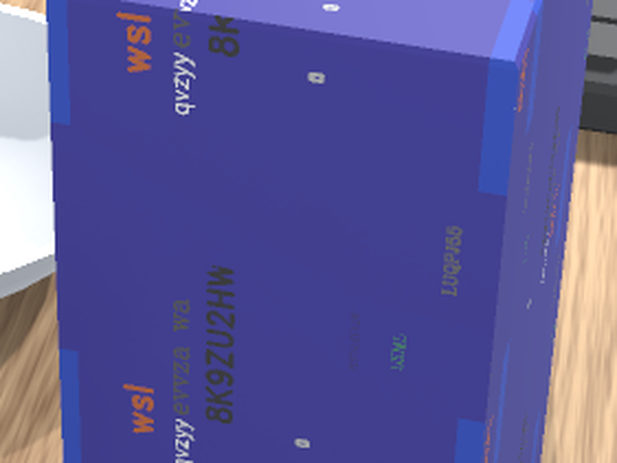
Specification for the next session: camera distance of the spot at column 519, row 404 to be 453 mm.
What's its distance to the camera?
388 mm.
